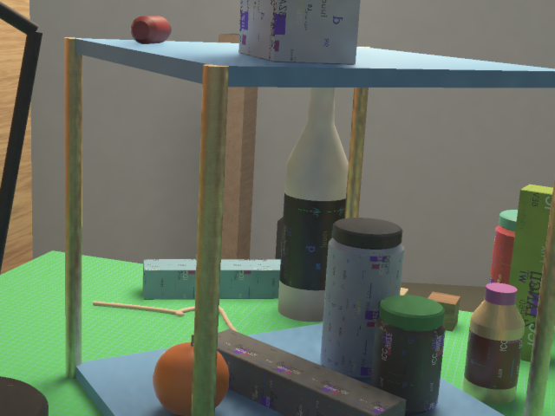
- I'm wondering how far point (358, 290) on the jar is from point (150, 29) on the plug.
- About 12.2 in.
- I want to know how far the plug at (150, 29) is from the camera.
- About 28.4 in.
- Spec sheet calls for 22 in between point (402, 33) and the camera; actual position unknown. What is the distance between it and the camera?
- About 157.9 in.
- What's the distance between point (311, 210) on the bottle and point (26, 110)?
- About 15.7 in.
